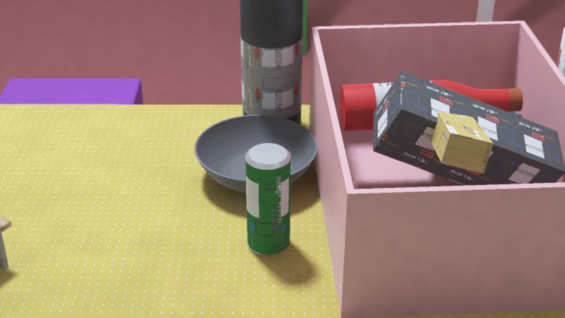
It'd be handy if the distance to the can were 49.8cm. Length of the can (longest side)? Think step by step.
Distance from the camera: about 103.5 cm
Opposite edges: (268, 143), (268, 254)
Size in pixels = 254 - 143 = 111 px
Focal length: about 870 px
Actual size = distance from the camera * size in pixels / focal length = 103.5 * 111 / 870 = 13.2 cm
